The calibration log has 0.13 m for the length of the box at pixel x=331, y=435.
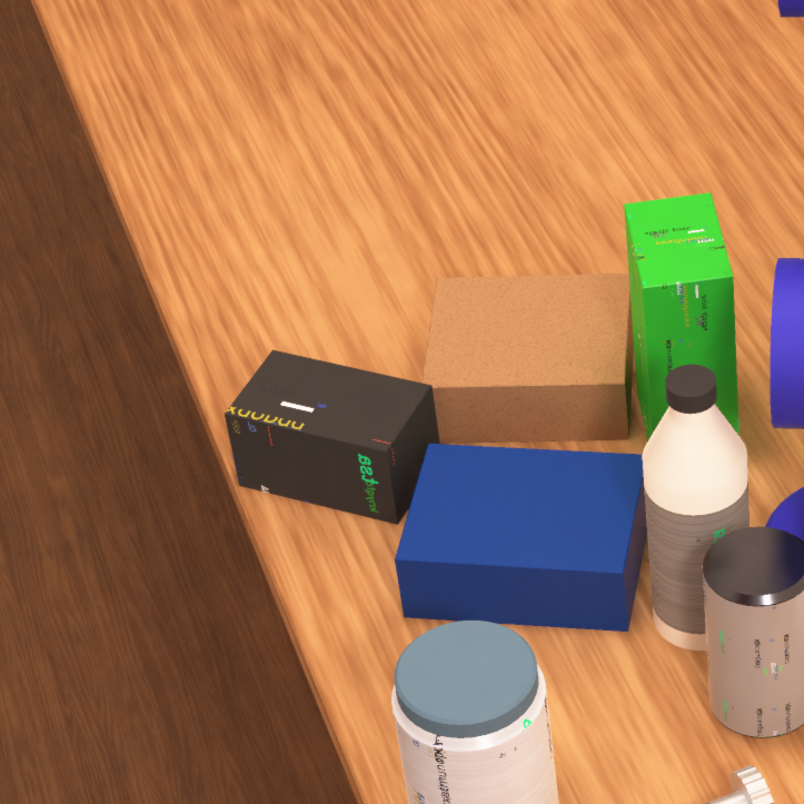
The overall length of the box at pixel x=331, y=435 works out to 0.13 m.
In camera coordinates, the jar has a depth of 1.45 m.
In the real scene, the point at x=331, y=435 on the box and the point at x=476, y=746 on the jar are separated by 0.34 m, point to point.
